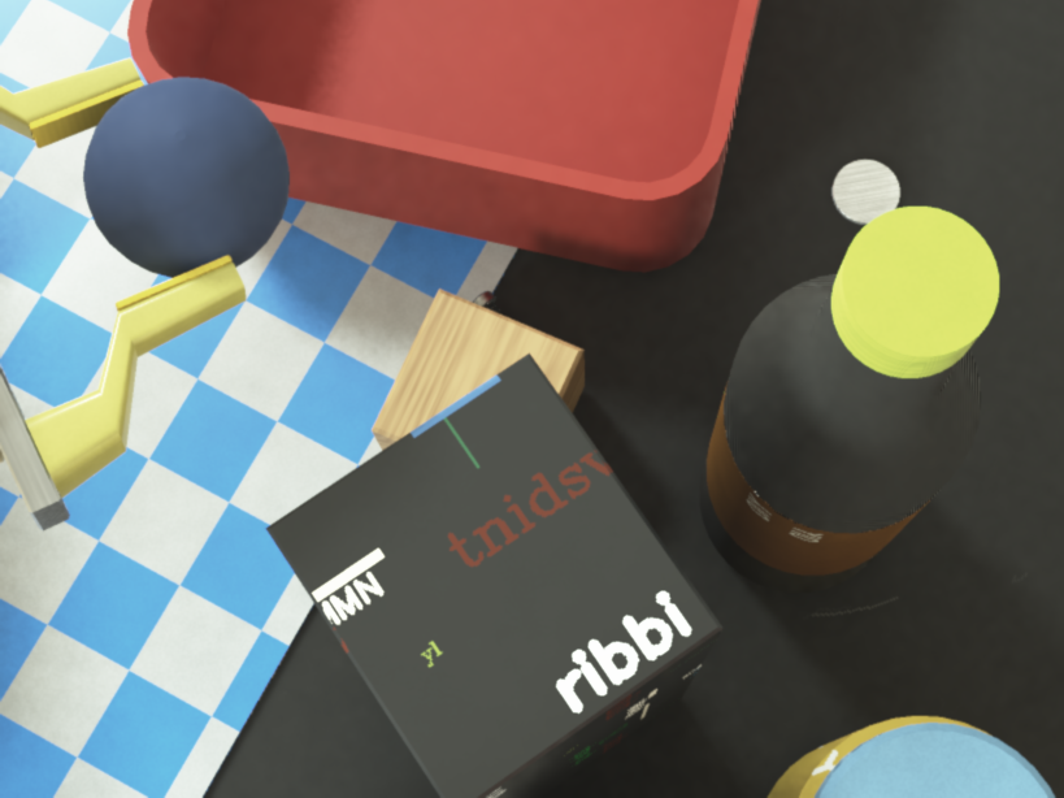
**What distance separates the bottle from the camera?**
Depth: 398 mm.

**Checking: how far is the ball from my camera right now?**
I'd estimate 352 mm.

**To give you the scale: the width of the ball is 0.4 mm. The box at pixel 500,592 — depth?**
Maybe 379 mm.

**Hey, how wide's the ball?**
Roughly 39 mm. The 0.4 mm figure must have the wrong number or unit.

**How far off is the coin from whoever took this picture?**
About 604 mm.

